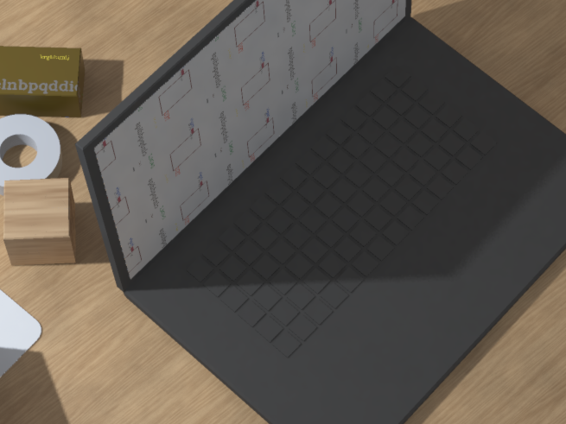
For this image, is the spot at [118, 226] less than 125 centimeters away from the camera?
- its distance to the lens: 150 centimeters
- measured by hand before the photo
No.

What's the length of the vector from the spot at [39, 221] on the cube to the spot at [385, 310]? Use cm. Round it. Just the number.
36

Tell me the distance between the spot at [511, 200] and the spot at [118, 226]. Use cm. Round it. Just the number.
43

